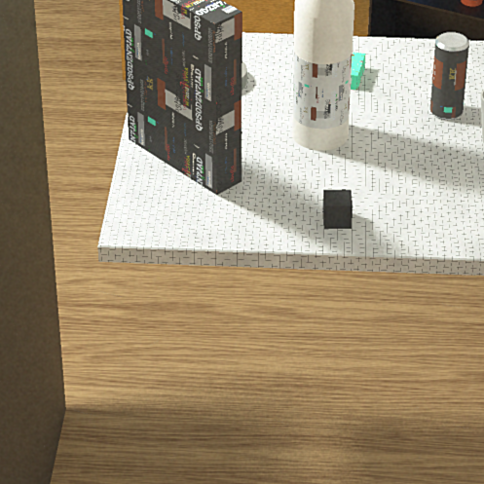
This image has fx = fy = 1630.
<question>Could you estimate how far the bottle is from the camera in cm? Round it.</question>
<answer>242 centimetres</answer>
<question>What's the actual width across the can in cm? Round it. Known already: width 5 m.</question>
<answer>That 5 m doesn't fit this picture. I'd estimate 5 centimetres.</answer>
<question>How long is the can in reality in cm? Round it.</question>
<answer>14 centimetres</answer>
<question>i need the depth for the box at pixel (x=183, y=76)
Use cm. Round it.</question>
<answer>235 centimetres</answer>
